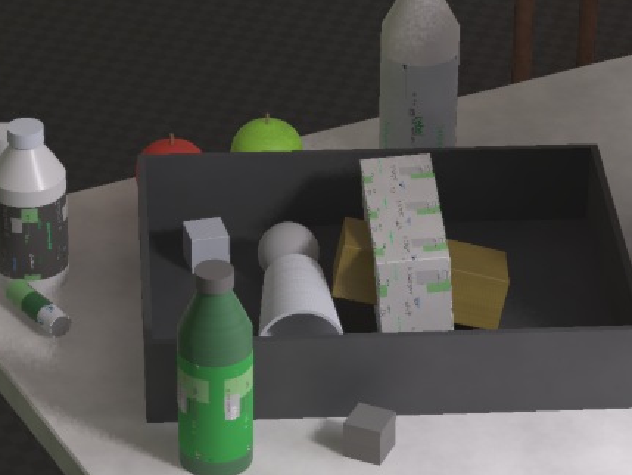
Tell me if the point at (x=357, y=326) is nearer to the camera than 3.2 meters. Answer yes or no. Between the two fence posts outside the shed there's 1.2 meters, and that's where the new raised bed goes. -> Yes.
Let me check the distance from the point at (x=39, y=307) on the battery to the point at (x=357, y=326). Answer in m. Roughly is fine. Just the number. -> 0.3
